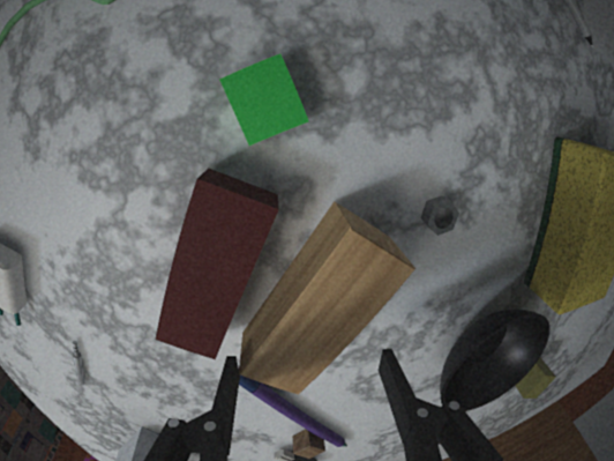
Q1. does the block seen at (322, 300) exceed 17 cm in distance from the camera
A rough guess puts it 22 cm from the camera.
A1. no

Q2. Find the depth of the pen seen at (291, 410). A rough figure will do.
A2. 18 cm

